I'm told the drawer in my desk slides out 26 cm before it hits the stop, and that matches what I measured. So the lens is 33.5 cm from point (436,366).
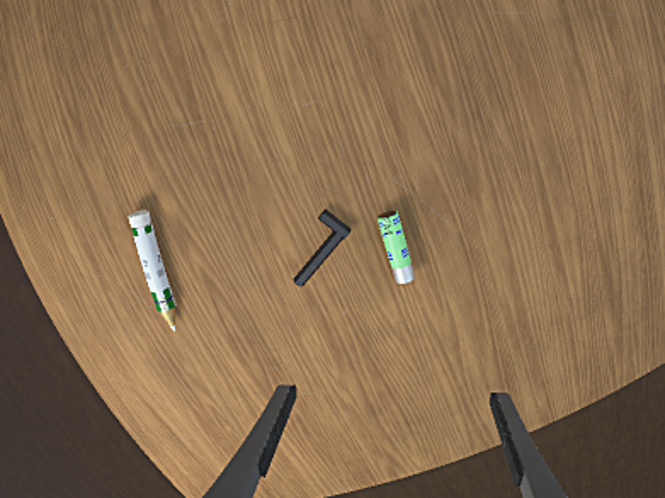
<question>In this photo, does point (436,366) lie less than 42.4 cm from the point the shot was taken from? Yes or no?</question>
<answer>yes</answer>
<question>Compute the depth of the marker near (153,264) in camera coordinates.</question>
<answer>29.4 cm</answer>
